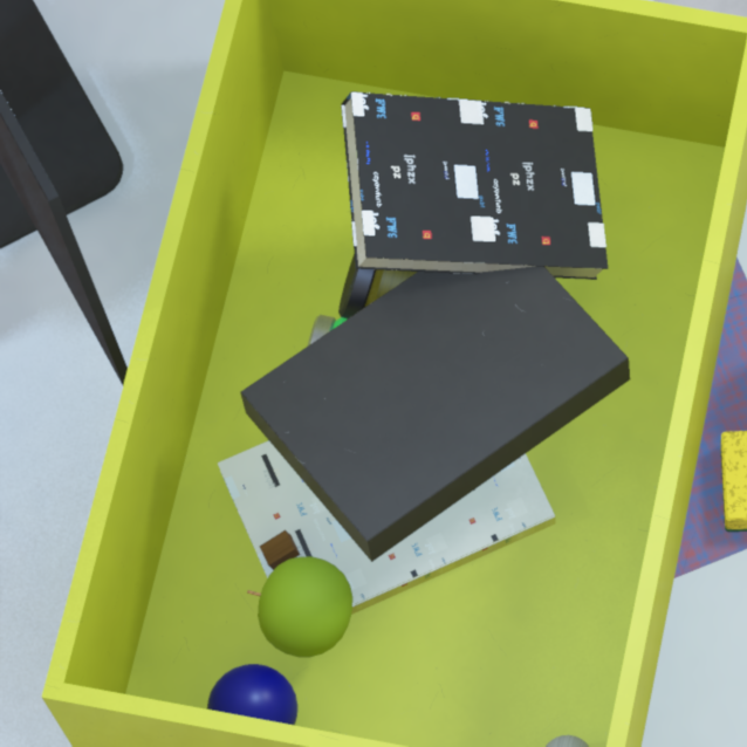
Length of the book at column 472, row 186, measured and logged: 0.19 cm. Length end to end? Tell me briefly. I think there's been a mix-up: it looks like 0.19 metres, not 0.19 cm.
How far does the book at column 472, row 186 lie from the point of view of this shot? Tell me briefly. The depth is 2.58 metres.
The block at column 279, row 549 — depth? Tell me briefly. Looks like 2.63 metres.
